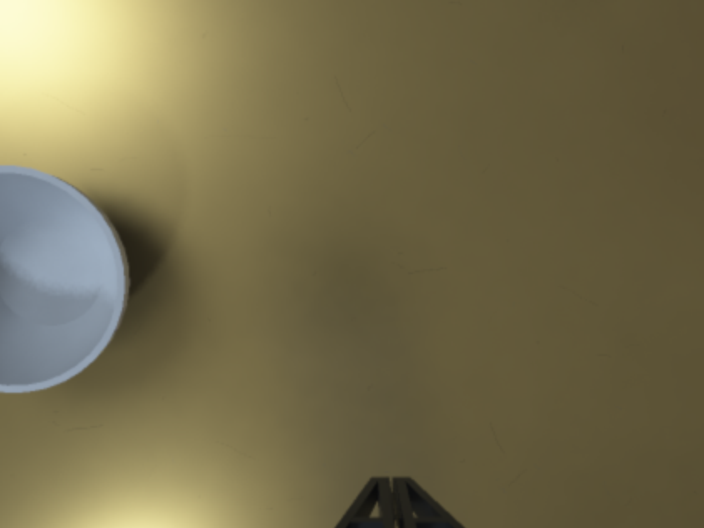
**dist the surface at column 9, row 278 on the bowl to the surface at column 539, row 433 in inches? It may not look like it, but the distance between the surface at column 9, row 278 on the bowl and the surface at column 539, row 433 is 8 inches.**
8 inches

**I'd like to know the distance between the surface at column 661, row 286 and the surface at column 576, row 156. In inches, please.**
Around 2.3 inches

